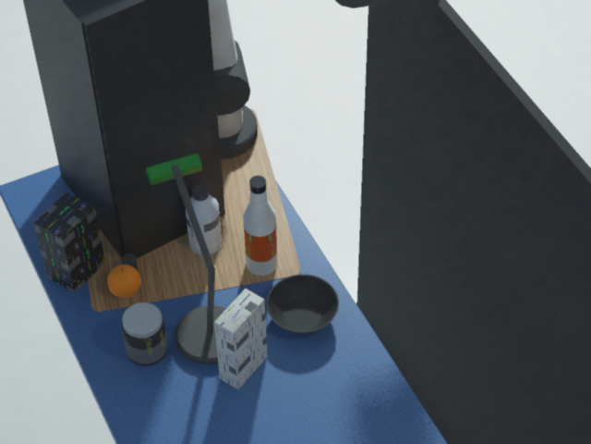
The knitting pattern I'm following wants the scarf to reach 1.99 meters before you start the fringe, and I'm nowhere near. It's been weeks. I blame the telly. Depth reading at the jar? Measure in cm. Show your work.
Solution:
True size ≈ 11.7 cm
Endpoints: (139, 302), (149, 366)
Size in the image = √((149 - 139)² + (366 - 302)²) = 65 px
Focal length ≈ 1340 px
Depth = focal length × true size / size in the image = 1340 × 11.7 / 65 = 241.2 cm
